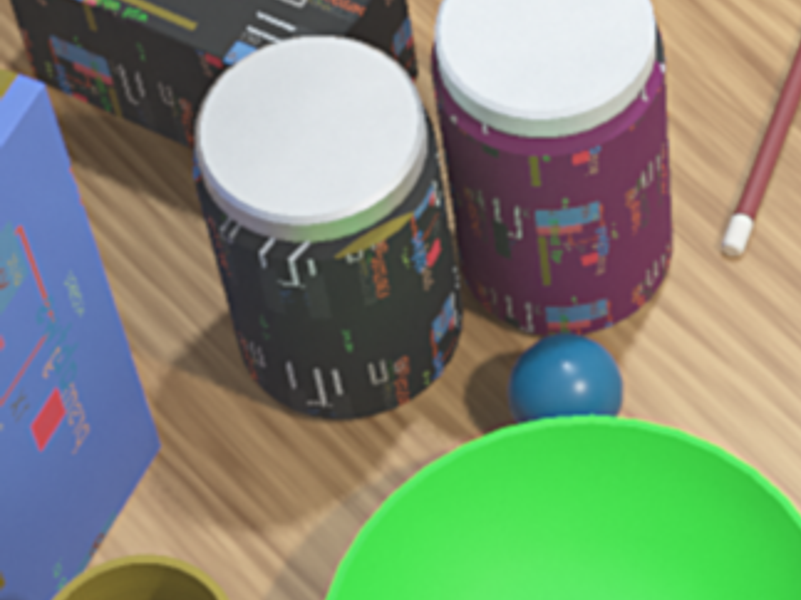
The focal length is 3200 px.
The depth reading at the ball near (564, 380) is 1155 mm.
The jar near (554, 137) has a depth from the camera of 1105 mm.
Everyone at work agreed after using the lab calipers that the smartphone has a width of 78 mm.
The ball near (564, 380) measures 40 mm across.
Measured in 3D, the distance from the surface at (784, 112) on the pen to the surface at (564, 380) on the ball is 166 mm.
